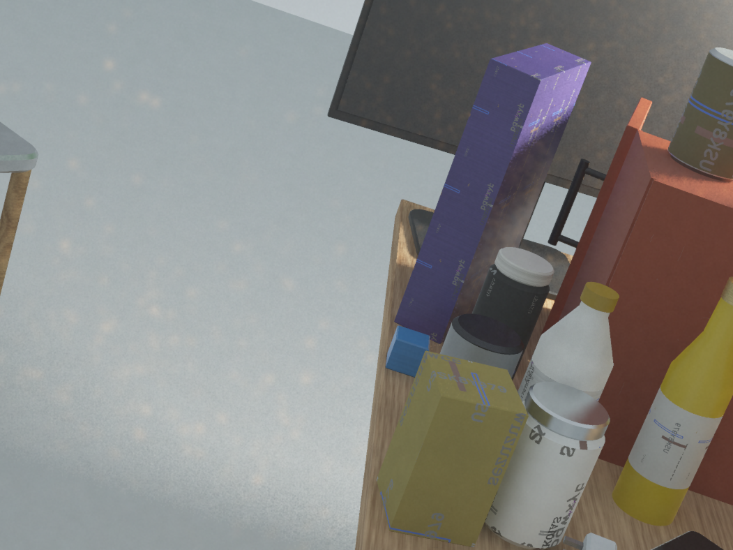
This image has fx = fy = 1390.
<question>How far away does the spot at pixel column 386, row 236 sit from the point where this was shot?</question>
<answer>3703 millimetres.</answer>
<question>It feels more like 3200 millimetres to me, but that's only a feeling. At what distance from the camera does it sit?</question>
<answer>3703 millimetres.</answer>
